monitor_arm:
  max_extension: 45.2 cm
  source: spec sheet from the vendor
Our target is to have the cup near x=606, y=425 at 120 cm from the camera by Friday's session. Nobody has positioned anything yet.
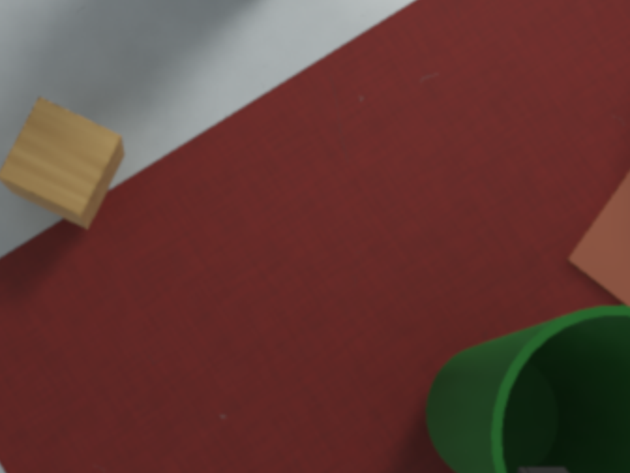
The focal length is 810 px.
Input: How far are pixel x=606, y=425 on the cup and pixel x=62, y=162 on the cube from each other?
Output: Between pixel x=606, y=425 on the cup and pixel x=62, y=162 on the cube, the distance is 22.6 cm.
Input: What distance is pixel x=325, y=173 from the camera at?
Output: The z-distance from the camera to pixel x=325, y=173 is 34.8 cm.
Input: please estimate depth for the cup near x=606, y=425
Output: The z-distance from the camera to the cup near x=606, y=425 is 32.2 cm.
